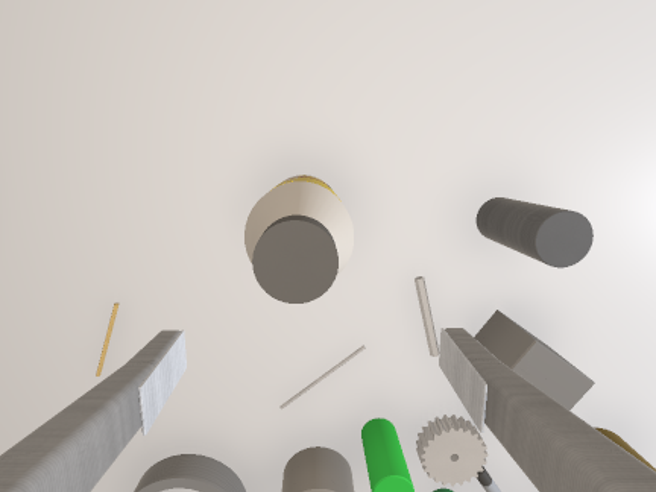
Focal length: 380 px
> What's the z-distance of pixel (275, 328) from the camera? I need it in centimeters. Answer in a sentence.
It's about 28.9 cm away.
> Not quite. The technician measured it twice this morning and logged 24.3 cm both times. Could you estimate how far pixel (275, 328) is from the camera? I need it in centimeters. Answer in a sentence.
That's 24.3 cm.
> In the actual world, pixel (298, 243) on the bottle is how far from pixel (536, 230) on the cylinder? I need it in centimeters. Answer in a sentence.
It comes to 11.8 cm.
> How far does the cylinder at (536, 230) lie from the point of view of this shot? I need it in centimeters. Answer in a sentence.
It's 17.3 cm away.
